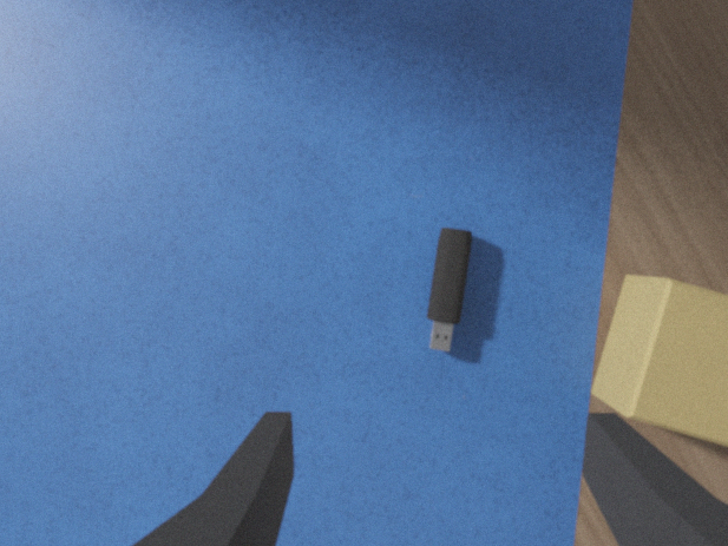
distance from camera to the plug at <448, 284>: 21.8 centimetres
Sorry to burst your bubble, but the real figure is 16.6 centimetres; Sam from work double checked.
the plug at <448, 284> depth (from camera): 16.6 centimetres
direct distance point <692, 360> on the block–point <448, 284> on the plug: 7.1 centimetres
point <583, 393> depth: 17.5 centimetres
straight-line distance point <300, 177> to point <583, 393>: 11.9 centimetres
